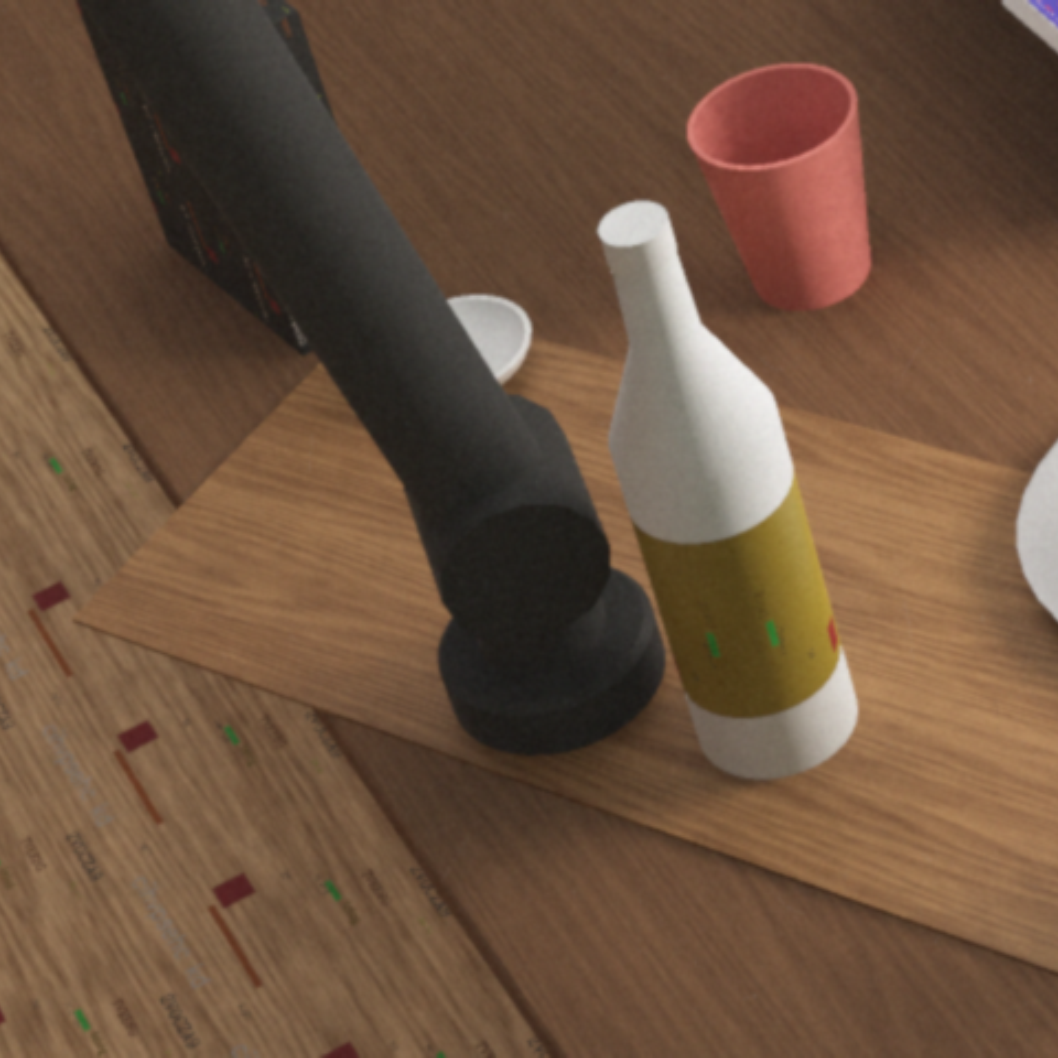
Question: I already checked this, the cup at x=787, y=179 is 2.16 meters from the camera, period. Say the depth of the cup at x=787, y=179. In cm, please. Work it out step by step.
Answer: Distance from the camera = 216.0 cm, as given
Answer: 216.0 cm
